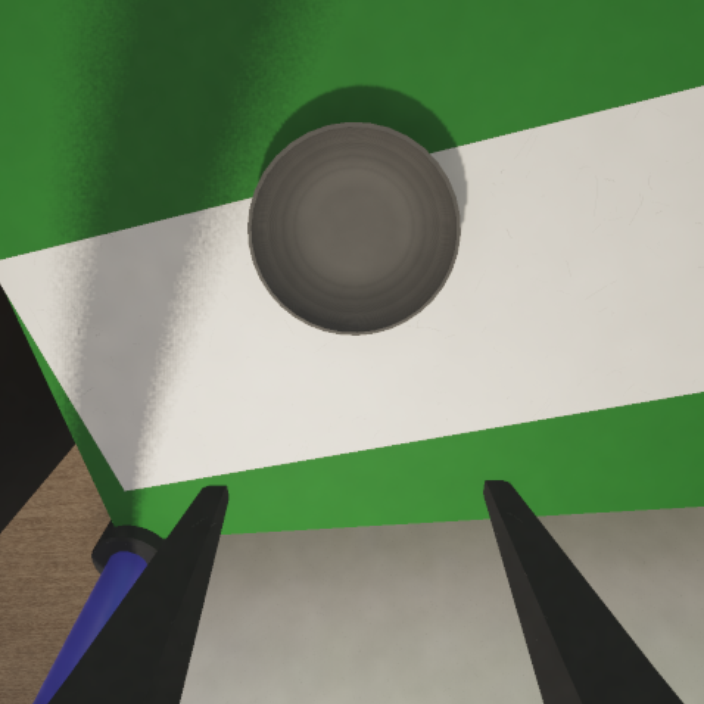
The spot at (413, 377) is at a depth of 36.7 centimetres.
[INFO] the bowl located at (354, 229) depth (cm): 31
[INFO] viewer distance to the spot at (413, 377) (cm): 36.7
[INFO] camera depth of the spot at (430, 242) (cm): 30.5
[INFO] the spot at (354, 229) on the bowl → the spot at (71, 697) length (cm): 28
